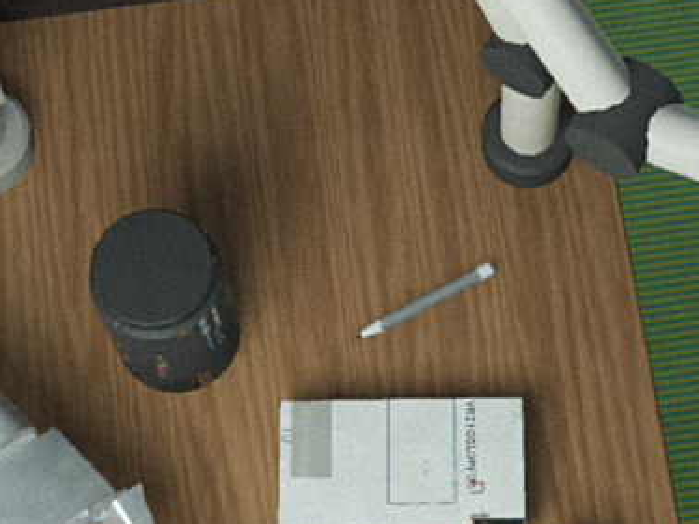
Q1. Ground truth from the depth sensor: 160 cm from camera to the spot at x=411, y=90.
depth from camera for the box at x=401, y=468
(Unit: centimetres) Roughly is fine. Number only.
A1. 147

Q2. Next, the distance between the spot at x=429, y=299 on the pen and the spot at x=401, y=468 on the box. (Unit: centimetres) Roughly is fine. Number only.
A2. 13

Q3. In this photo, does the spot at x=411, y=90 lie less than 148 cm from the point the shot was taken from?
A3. no

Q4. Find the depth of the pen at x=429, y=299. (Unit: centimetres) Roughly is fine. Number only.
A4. 154

